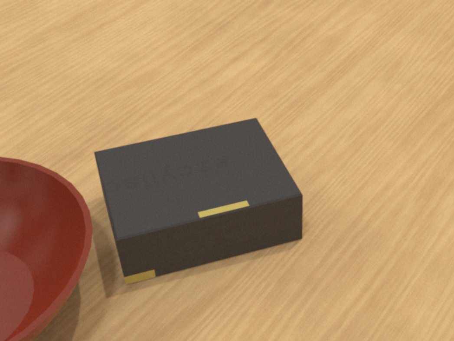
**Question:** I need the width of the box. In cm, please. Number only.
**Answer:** 8.9

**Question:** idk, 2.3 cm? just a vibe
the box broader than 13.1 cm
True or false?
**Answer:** False

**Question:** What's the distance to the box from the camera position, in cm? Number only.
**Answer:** 33.1

